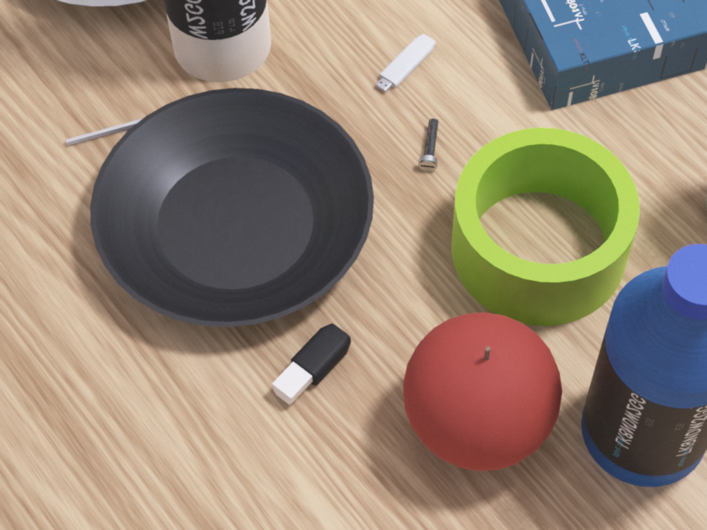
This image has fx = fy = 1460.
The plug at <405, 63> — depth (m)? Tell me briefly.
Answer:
The plug at <405, 63> has a depth from the camera of 0.879 metres.
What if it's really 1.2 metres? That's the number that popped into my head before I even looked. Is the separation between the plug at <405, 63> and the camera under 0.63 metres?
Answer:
No
